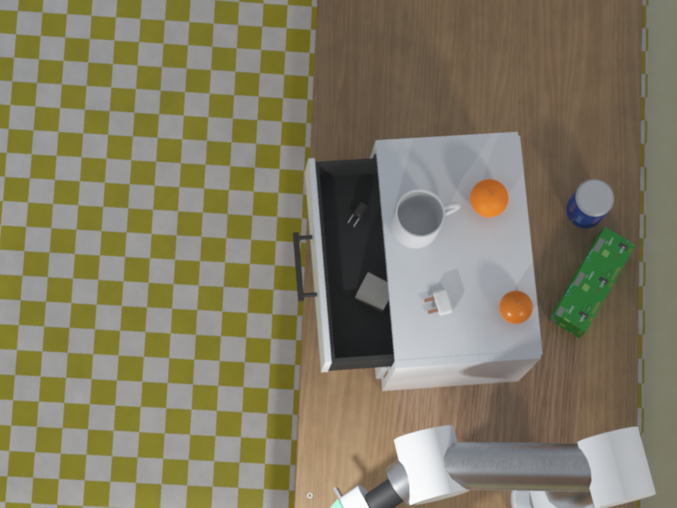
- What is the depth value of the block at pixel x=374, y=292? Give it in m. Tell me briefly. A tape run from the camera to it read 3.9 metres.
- The range from the camera to the block at pixel x=374, y=292 is 3.9 metres.
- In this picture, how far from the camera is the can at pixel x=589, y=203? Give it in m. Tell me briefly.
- Measured from the camera, the can at pixel x=589, y=203 is 4.07 metres away.
